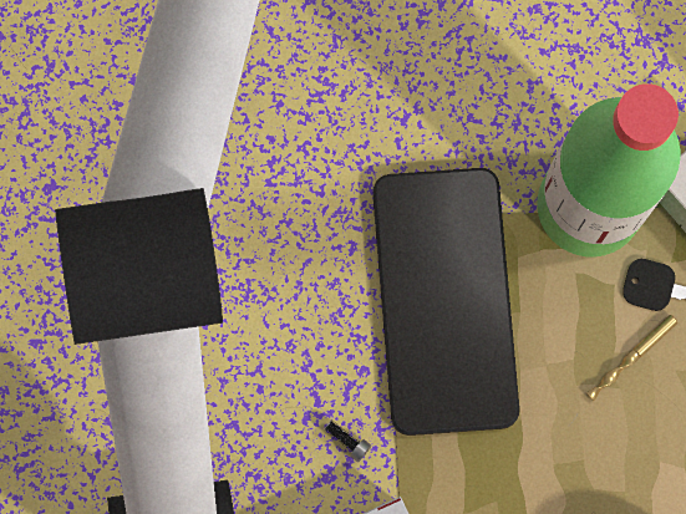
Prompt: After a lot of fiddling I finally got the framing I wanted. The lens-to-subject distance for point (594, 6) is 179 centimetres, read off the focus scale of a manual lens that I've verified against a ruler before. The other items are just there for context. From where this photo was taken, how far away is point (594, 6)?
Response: 179 centimetres, going by the figure you gave.

